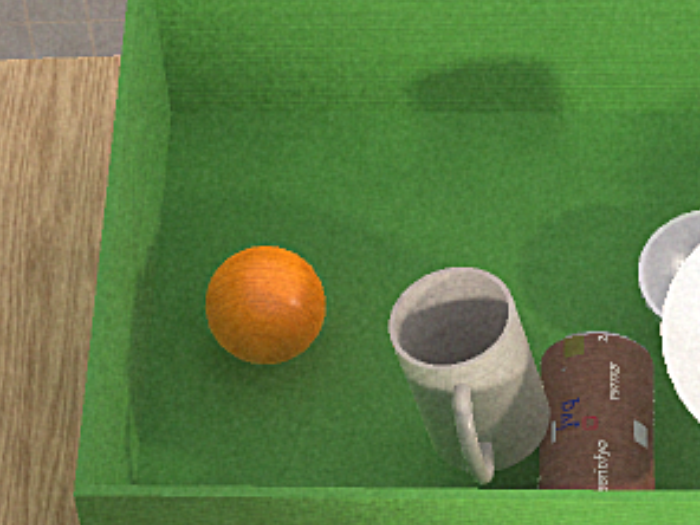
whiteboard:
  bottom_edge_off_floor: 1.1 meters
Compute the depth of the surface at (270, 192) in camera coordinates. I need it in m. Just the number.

2.19

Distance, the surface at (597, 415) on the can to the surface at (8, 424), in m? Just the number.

0.36

